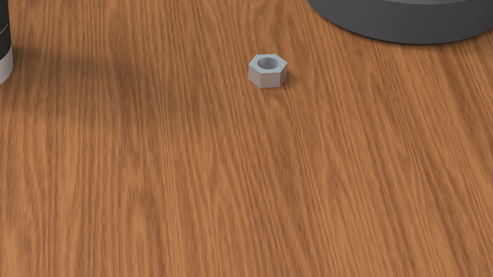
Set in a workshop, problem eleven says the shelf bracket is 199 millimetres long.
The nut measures 21 millimetres across.
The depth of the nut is 742 millimetres.
